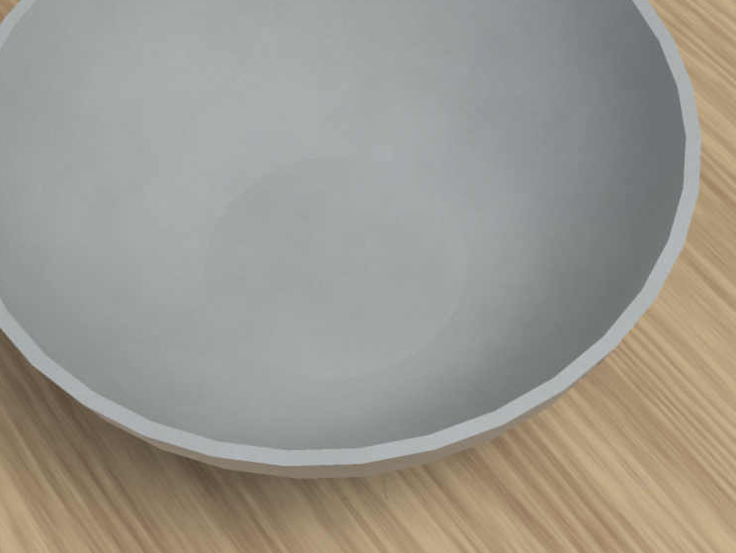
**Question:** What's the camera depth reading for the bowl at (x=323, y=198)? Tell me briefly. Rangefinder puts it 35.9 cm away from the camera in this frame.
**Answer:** I'll go with the given 35.9 cm.

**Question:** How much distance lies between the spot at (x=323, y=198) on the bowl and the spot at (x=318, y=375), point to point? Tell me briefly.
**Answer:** It comes to 4.8 cm.

